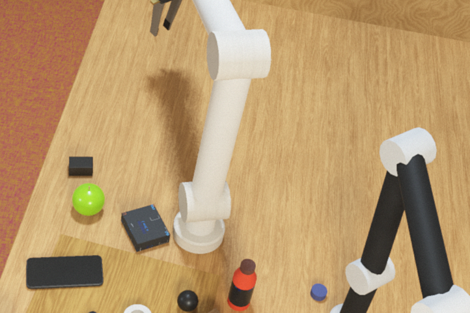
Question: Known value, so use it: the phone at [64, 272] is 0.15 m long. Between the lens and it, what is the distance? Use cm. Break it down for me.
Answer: Actual size = 15.0 cm (from the question)
Edges: (26, 273), (102, 270)
Size in pixels = √((102 - 26)² + (273 - 270)²) = 76 px
Focal length ≈ 880 px
Depth = focal length · actual size / size in pixels = 880 · 15.0 / 76 = 173.7 cm
